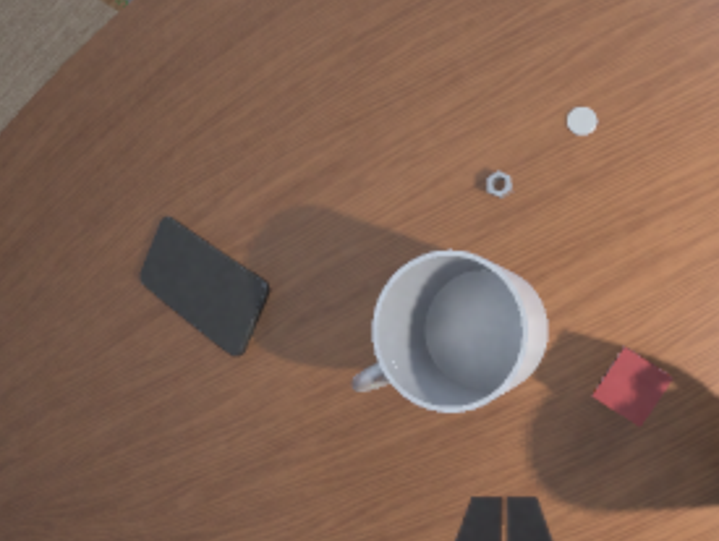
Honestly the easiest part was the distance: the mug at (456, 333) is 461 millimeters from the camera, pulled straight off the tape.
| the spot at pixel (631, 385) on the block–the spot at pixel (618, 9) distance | 329 millimeters |
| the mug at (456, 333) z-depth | 461 millimeters |
